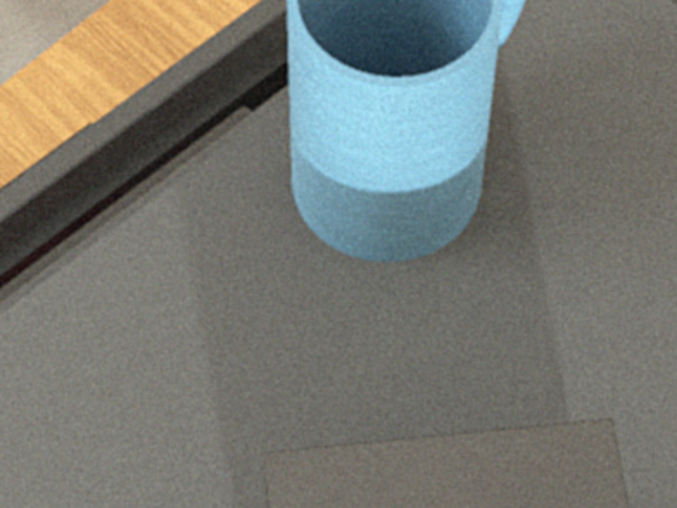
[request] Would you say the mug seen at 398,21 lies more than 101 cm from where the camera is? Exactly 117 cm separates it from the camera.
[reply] Yes
